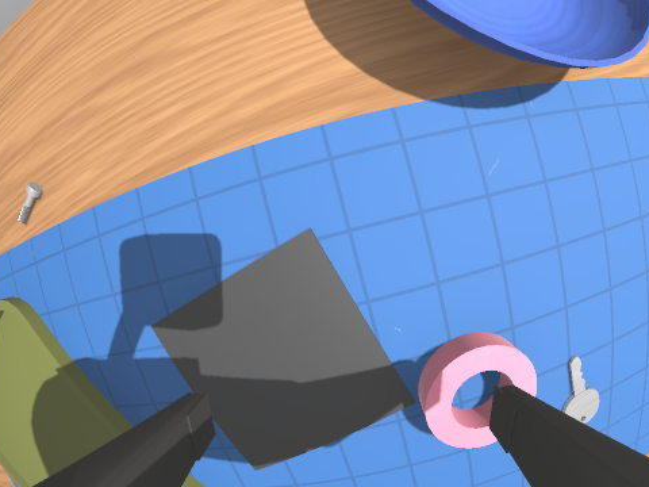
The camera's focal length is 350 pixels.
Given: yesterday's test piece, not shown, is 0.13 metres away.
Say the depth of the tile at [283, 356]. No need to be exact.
roughly 0.16 metres
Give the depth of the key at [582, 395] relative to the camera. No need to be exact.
roughly 0.15 metres
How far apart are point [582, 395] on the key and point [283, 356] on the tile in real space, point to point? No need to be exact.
roughly 0.17 metres
